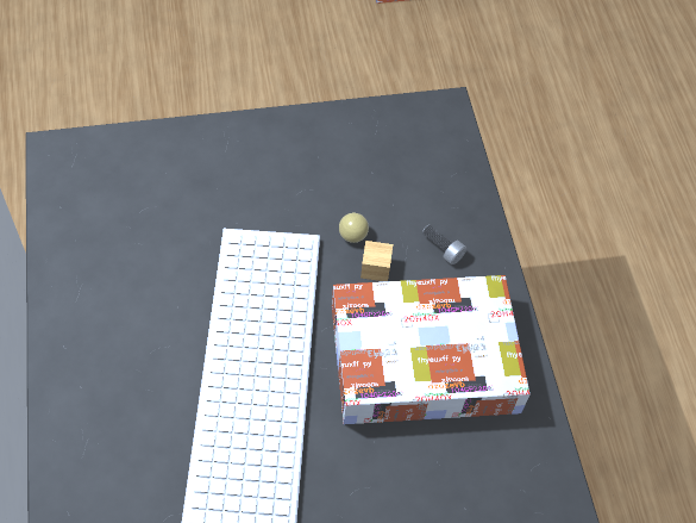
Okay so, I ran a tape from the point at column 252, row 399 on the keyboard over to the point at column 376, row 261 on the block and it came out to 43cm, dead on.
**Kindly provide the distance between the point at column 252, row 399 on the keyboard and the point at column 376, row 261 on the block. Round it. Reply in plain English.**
It's 43cm.

